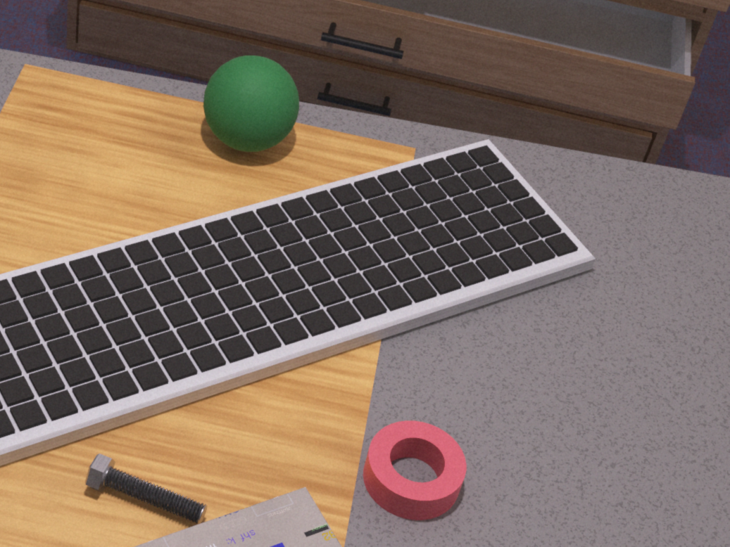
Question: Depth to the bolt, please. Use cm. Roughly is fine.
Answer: ~82 centimetres

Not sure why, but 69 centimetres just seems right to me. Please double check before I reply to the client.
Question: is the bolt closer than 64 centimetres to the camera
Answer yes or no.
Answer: no

